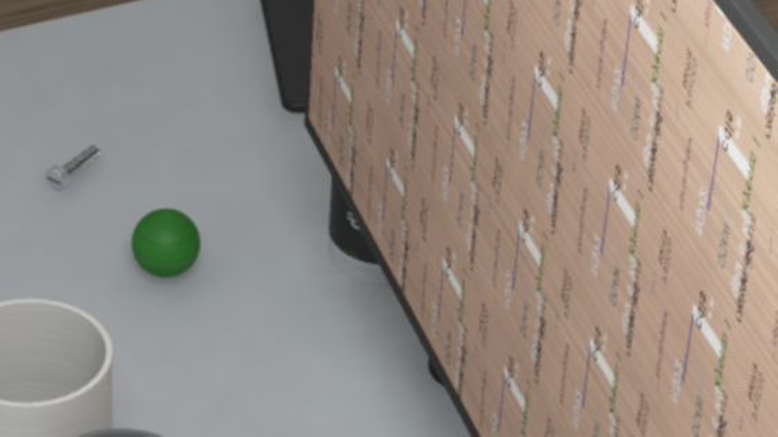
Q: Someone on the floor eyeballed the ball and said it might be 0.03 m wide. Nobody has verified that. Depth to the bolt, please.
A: 1.77 m.
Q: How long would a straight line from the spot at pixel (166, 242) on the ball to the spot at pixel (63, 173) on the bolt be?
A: 0.11 m.
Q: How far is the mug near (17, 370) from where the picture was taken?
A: 1.57 m.
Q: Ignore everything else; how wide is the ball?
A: 0.04 m.
